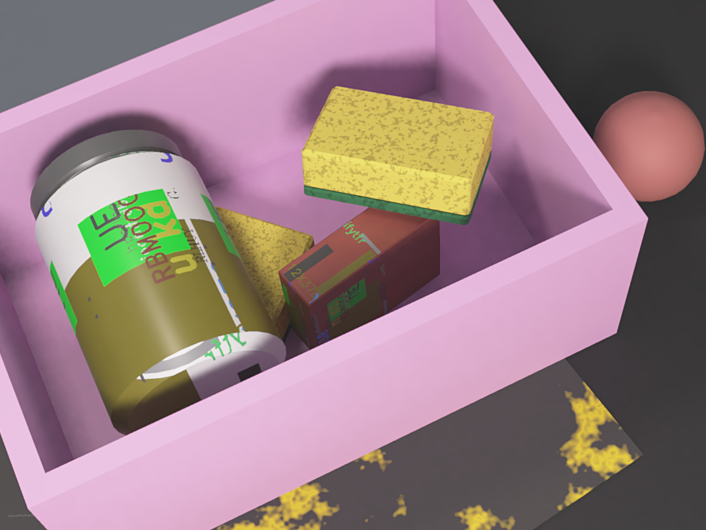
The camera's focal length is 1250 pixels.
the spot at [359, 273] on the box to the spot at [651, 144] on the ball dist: 6.9 in
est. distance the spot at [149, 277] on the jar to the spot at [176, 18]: 51.2 in
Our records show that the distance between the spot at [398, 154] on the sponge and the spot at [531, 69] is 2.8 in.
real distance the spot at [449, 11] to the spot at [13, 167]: 8.8 in
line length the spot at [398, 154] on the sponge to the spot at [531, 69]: 2.8 in
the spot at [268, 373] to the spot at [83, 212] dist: 4.5 in
